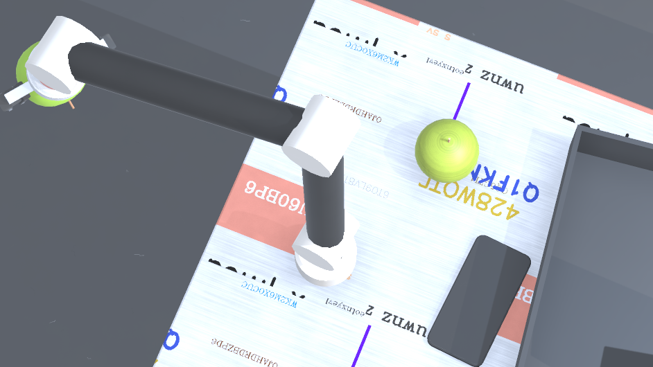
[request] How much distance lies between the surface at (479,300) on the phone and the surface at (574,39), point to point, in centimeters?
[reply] They're about 91 centimeters apart.
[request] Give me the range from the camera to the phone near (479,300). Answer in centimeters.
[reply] Approximately 224 centimeters.
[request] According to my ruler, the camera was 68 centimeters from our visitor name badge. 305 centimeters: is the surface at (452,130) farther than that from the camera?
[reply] No
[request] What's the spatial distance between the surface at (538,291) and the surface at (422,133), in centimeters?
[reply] Estimated: 23 centimeters.
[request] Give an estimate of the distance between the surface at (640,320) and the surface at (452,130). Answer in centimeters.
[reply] approx 30 centimeters
